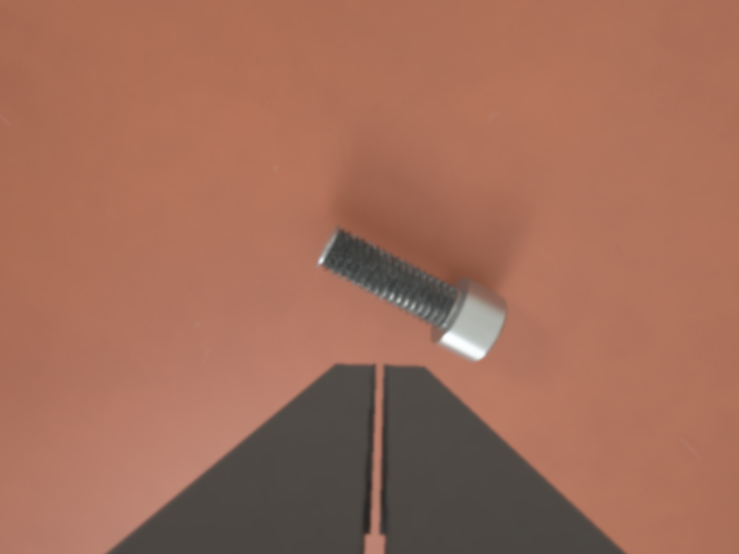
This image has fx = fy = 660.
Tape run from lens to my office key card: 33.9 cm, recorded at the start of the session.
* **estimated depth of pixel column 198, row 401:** 25.5 cm.
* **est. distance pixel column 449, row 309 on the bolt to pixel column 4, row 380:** 17.2 cm.
